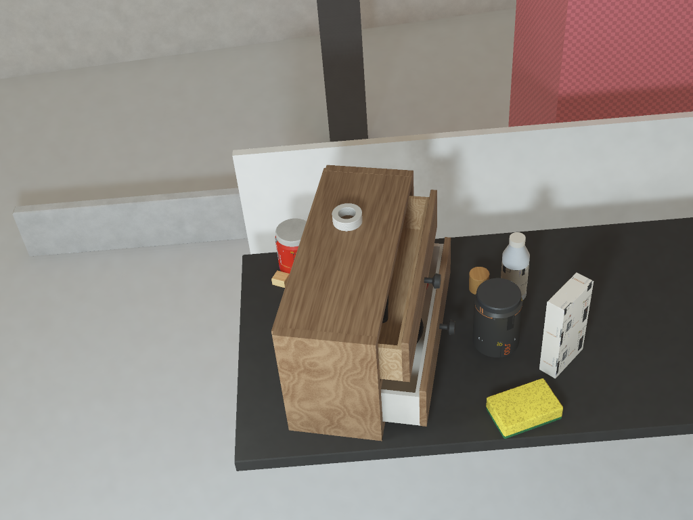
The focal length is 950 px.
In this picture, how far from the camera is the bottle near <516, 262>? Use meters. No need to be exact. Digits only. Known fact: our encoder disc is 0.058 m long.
1.8

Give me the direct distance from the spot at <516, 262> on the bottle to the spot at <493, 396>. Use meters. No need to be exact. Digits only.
0.3

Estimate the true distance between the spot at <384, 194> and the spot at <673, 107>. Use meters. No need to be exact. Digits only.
1.1

